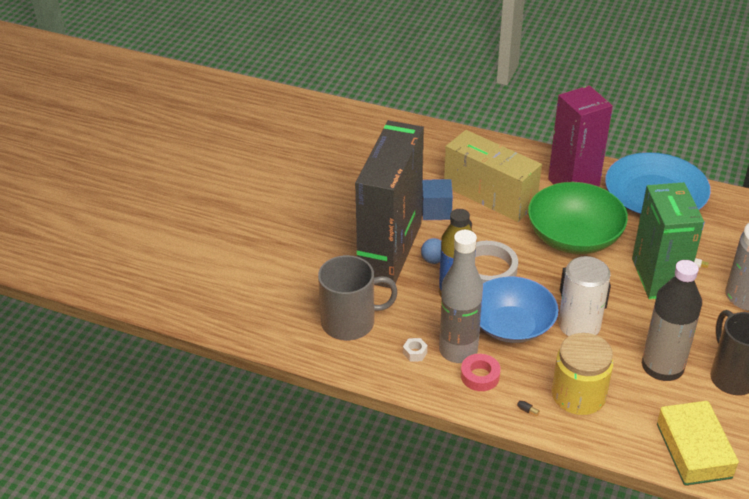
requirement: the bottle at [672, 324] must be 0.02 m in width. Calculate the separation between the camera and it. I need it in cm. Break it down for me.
True size ≈ 6.3 cm
Endpoints: (652, 315), (696, 325)
Size in pixels = sqrt((696 - 652)^2 + (325 - 315)^2) = 45 px
Focal length ≈ 1110 px
Distance from the camera = focal length * true size / size in pixels = 1110 * 6.3 / 45 = 155.4 cm
